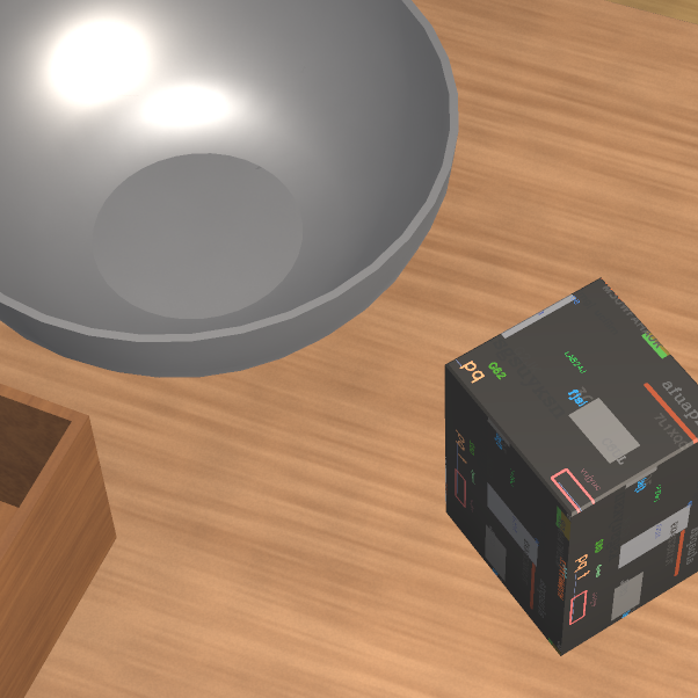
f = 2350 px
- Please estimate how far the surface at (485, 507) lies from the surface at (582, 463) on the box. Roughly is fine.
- 0.06 m
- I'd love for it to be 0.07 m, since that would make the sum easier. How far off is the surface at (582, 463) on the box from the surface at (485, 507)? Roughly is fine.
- 0.06 m
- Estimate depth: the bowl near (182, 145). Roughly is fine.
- 0.88 m
